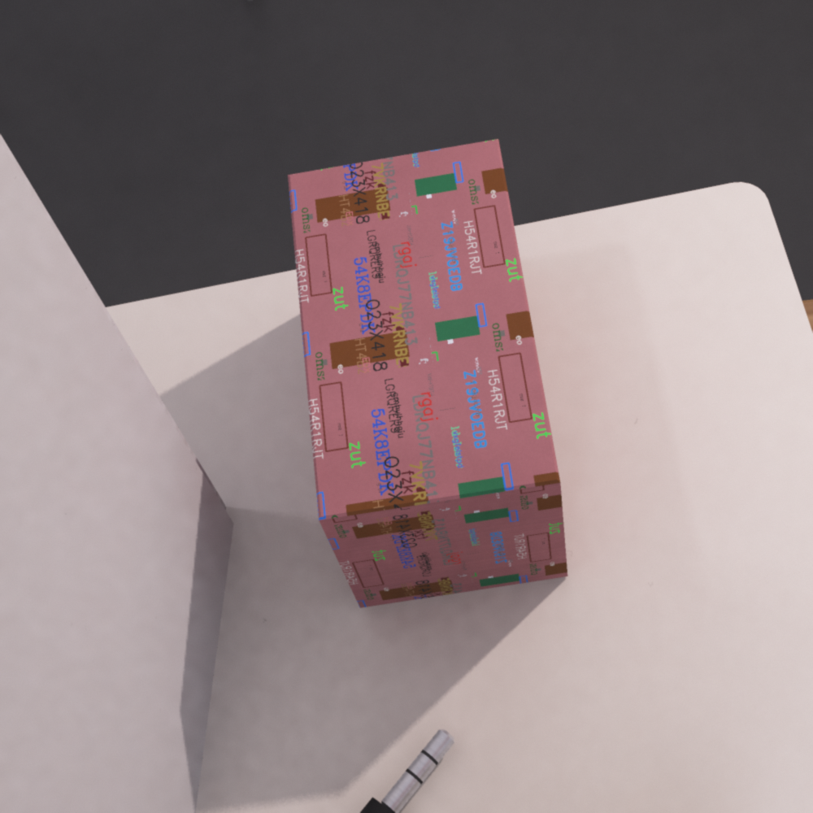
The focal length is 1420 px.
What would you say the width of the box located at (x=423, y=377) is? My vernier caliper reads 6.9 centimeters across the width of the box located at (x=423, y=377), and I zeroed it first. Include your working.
Actual span ≈ 6.9 cm (your figure)
So the width is 6.9 cm.
